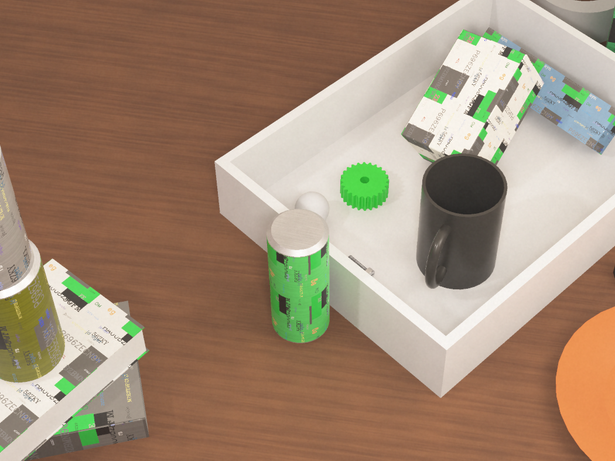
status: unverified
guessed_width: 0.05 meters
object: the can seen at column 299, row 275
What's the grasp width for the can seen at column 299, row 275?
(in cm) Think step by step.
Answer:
Distance ~ 106.6 cm
Edge pixels: (269, 276), (329, 275)
Span in the image = sqrt((329 - 269)**2 + (276 - 275)**2) = 60 px
Focal length ~ 1240 px
True span = distance * span in the image / focal length = 106.6 * 60 / 1240 = 5.2 cm
